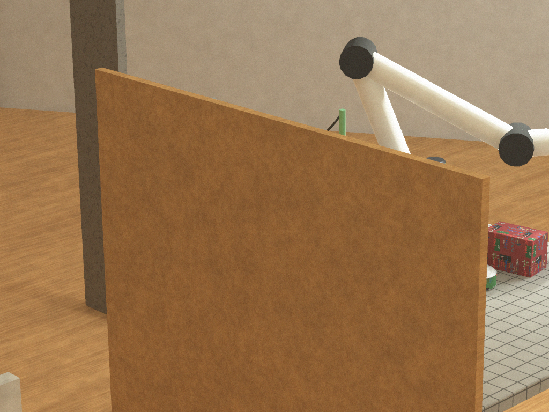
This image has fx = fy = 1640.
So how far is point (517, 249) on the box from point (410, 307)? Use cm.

~63 cm

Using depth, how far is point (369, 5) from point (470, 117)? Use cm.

~289 cm

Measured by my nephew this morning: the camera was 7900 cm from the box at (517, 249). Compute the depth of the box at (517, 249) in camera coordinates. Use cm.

It looks closer to 349 cm, so I'd double-check that 7900 cm.

